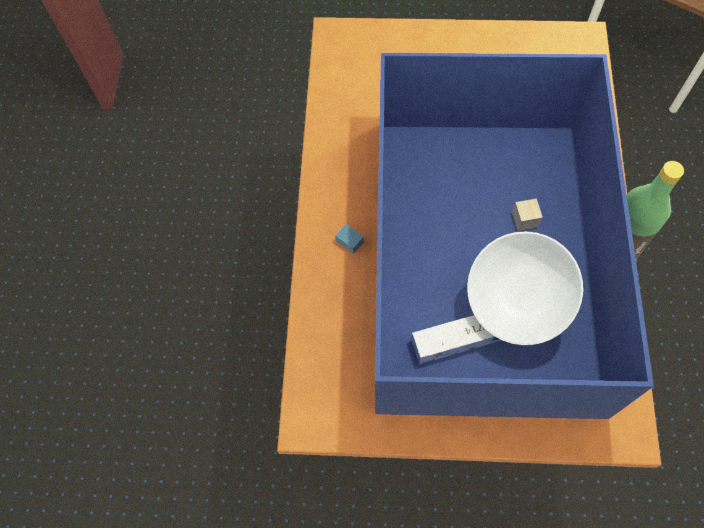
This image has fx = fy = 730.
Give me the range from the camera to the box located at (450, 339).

4.1 ft

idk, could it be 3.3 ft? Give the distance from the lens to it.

4.1 ft

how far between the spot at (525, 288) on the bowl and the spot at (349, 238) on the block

1.1 ft

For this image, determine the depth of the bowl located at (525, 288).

4.2 ft

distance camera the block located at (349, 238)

4.5 ft

